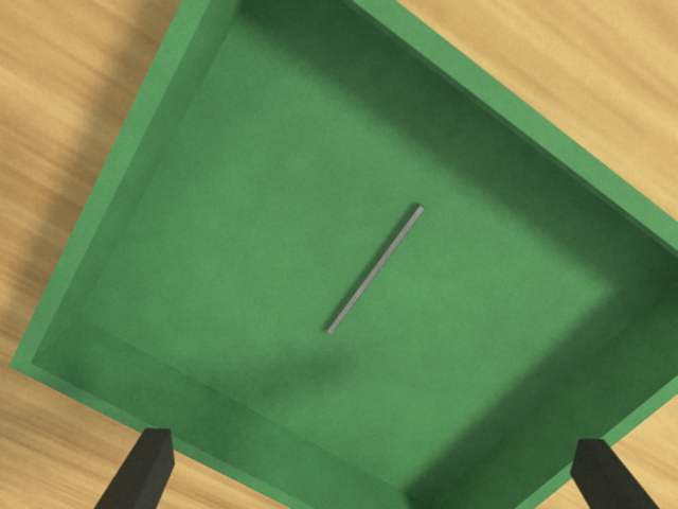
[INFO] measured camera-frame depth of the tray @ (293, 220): 152 mm
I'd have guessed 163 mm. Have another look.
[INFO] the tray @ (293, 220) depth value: 152 mm
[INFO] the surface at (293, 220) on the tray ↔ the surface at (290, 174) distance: 15 mm
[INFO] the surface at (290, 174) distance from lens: 147 mm
